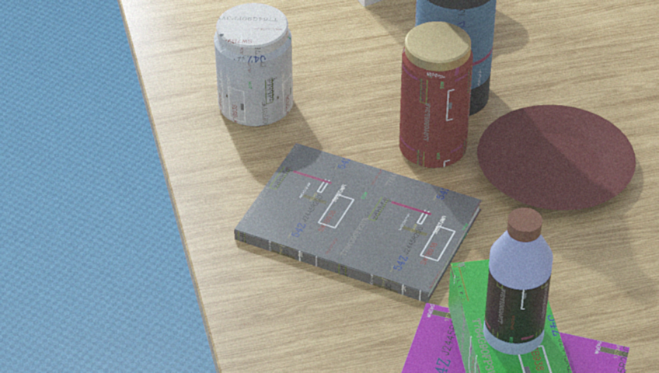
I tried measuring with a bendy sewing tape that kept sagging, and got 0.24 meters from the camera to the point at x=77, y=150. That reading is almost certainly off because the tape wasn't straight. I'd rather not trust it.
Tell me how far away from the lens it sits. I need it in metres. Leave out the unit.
3.1
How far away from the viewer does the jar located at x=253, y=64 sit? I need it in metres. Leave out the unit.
1.88
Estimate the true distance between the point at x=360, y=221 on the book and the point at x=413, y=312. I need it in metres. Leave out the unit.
0.13
